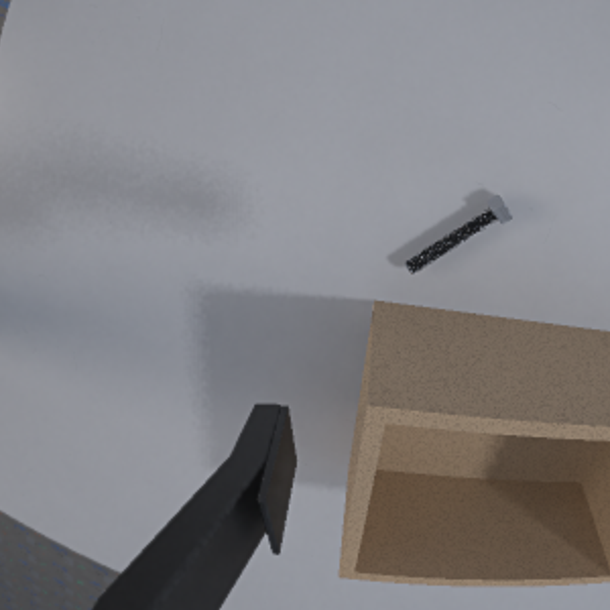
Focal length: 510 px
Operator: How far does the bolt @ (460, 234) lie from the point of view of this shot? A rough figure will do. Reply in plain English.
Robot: Around 0.22 m.
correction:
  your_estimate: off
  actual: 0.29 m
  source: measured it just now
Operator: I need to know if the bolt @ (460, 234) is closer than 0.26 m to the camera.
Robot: No
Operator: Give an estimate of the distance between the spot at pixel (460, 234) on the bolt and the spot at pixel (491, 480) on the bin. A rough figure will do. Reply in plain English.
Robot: 0.23 m
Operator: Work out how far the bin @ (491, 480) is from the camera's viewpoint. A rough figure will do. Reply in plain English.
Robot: The depth is 0.4 m.
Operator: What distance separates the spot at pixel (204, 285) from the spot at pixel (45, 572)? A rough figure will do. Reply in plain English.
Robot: 3.04 m
